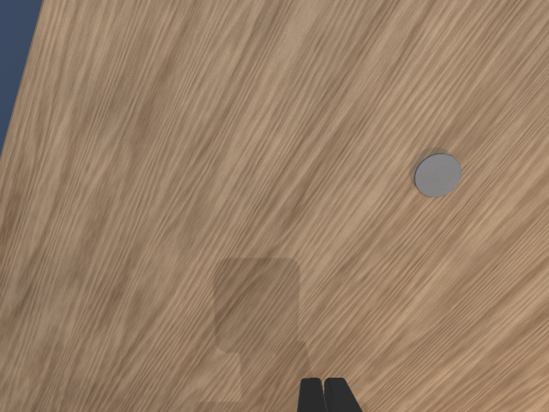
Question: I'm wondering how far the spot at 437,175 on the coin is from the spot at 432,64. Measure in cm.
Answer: It comes to 5.5 cm.

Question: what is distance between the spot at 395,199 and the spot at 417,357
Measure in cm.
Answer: Straight line: 11.5 cm.

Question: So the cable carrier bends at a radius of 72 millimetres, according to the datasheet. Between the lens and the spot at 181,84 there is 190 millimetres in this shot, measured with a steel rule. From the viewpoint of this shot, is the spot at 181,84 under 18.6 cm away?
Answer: No.

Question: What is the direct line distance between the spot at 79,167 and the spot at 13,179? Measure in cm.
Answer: Straight line: 4.3 cm.

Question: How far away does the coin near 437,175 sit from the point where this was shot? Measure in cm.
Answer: It's 20 cm away.

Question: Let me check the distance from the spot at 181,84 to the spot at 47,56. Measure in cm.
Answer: It comes to 7 cm.

